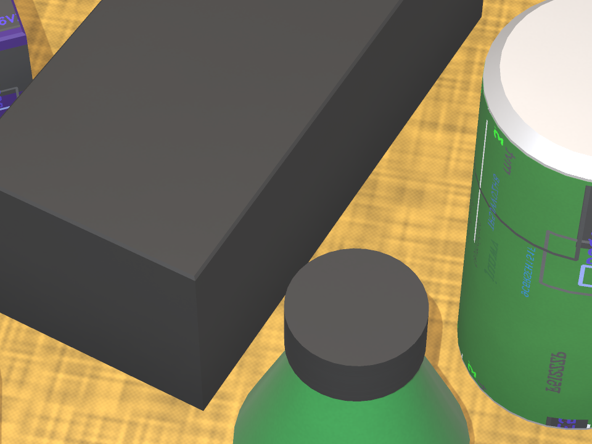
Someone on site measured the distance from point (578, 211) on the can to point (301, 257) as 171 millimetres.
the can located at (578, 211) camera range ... 704 millimetres
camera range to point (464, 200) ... 880 millimetres
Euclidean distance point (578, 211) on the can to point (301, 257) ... 171 millimetres
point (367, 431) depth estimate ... 587 millimetres
